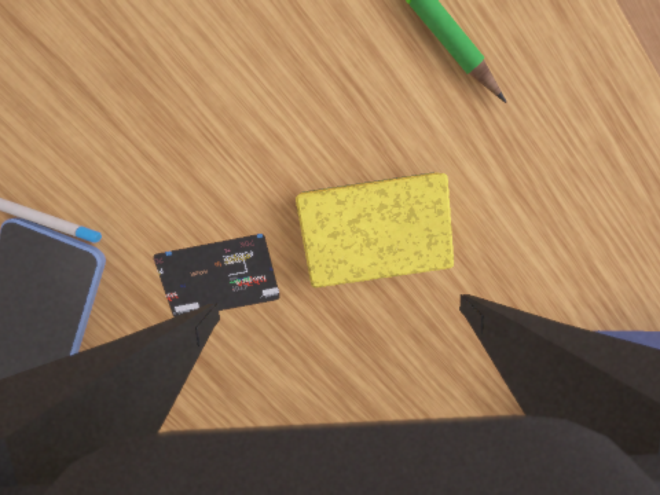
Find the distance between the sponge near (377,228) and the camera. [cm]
23.5 cm.
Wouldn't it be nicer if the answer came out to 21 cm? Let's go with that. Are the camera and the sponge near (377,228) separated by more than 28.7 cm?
No.
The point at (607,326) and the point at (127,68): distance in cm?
40.7 cm.
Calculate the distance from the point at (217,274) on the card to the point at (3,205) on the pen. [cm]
15.1 cm.
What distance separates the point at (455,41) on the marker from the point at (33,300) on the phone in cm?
34.9 cm.
